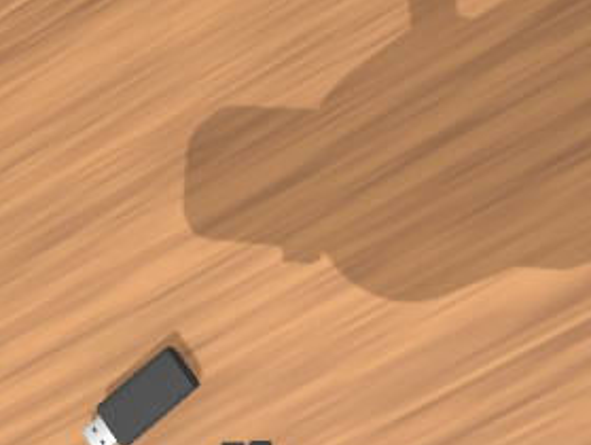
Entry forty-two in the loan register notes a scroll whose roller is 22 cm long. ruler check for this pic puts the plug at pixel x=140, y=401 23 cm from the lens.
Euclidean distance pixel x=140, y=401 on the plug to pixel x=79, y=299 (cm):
4.9
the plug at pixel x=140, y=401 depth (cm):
23
